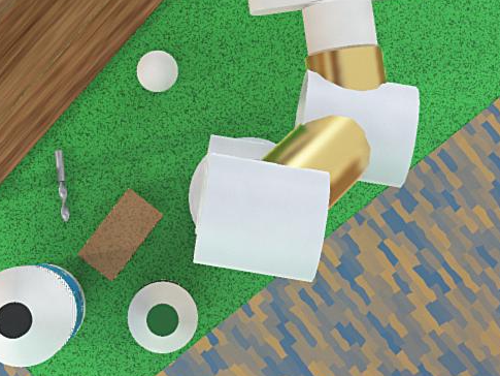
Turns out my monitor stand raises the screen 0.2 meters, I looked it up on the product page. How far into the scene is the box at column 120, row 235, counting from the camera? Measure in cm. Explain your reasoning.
Real size ≈ 8.5 cm
Edge pixels: (95, 267), (146, 201)
Apparent size = √((146 − 95)² + (267 − 201)²) = 83 px
Focal length ≈ 1480 px
Depth = focal length × real size / apparent size = 1480 × 8.5 / 83 = 151.6 cm
